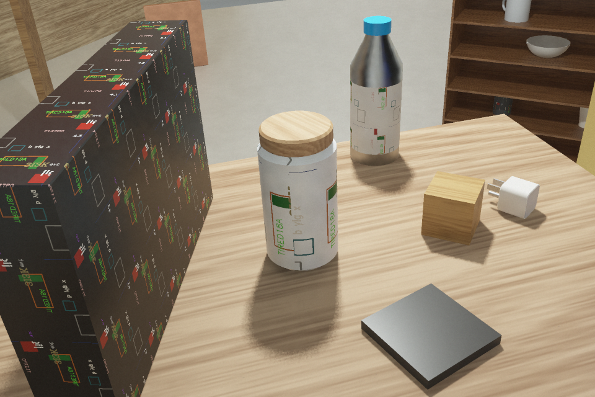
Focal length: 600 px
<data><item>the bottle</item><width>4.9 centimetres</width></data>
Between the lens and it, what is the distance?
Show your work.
Physical span ≈ 4.9 cm (as stated)
Opposite edges: (350, 90), (401, 90)
Span in pixels = 401 - 350 = 51 px
Distance = focal length × physical span / span in pixels = 600 × 4.9 / 51 = 57.6 cm
